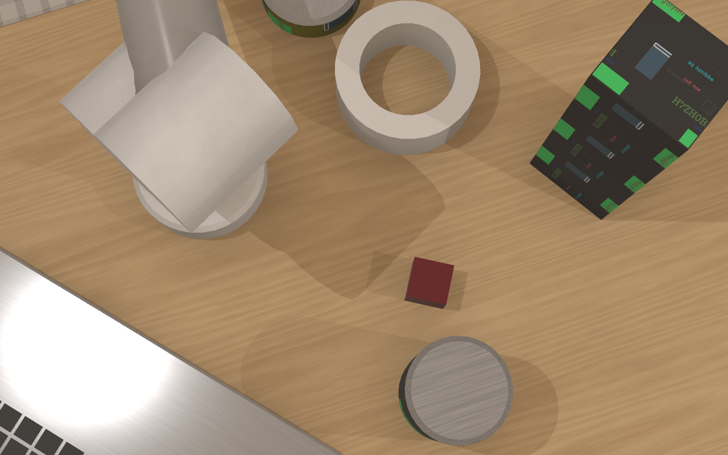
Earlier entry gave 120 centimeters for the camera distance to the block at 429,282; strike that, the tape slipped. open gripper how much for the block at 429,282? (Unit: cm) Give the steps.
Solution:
Depth ~ 77.0 cm
Endpoints: (409, 278), (449, 287)
Span in pixels = sqrt((449 - 409)**2 + (287 - 278)**2) = 41 px
Focal length ~ 1000 px
True span = depth * span in pixels / focal length = 77.0 * 41 / 1000 = 3.2 cm
